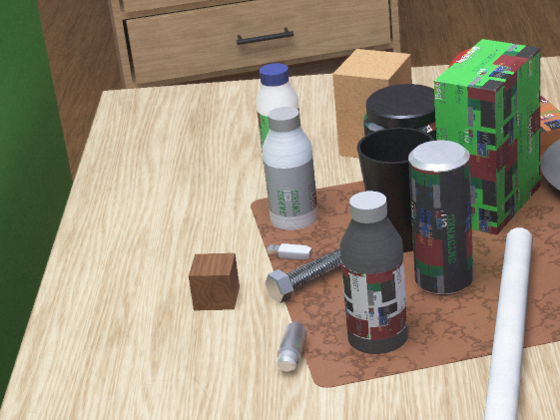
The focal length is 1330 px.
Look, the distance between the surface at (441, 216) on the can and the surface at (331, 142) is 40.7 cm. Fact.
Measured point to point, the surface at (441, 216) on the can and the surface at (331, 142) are 40.7 cm apart.
